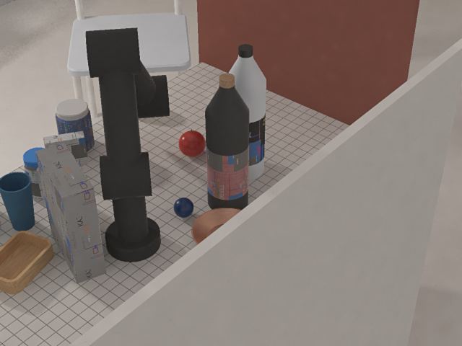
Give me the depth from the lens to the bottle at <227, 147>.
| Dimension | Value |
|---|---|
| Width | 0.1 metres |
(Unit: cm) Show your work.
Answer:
Physical size ≈ 10.0 cm (from the question)
Edge pixels: (206, 141), (248, 141)
Apparent size = 248 − 206 = 42 px
Focal length ≈ 780 px
Depth = focal length × physical size ÷ apparent size = 780 × 10.0 ÷ 42 = 185.7 cm
